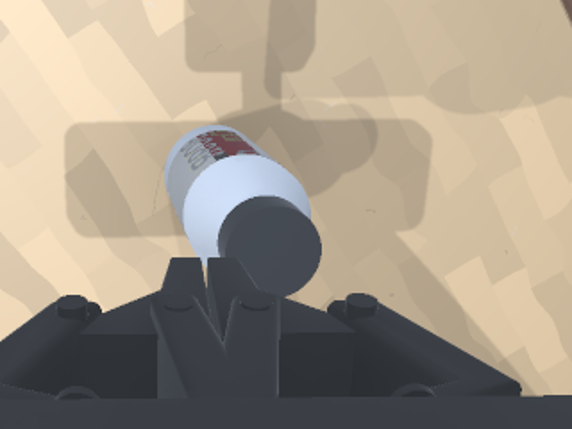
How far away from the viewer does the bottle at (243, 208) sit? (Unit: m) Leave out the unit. 0.228
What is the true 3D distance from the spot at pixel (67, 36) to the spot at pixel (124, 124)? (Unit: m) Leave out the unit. 0.044
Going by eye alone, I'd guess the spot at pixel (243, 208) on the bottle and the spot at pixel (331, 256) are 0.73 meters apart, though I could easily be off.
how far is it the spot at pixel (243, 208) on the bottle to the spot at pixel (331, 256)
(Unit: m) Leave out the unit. 0.133
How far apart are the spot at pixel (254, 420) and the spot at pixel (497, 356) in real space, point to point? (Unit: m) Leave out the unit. 0.35
